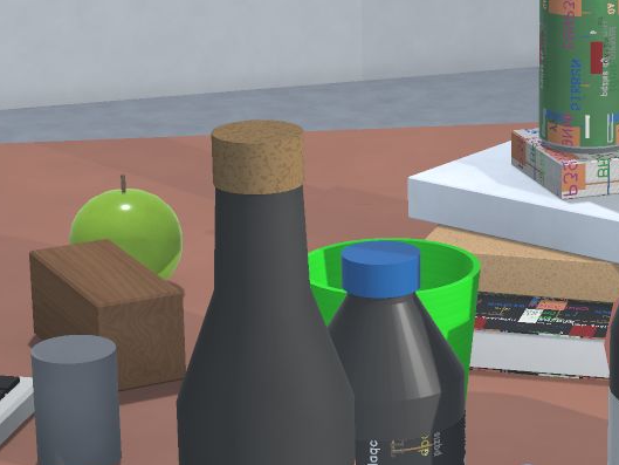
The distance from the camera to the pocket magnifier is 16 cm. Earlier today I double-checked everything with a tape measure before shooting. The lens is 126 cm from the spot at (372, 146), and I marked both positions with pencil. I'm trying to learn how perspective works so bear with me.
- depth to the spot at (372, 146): 126 cm
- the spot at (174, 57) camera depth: 349.8 cm
